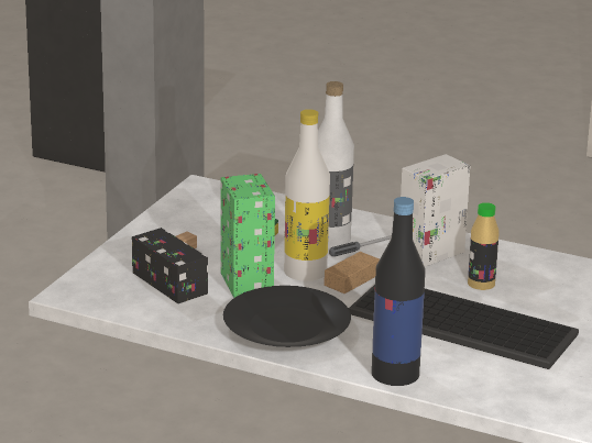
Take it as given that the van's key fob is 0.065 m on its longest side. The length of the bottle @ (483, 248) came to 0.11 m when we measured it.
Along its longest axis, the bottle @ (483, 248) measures 0.11 m.
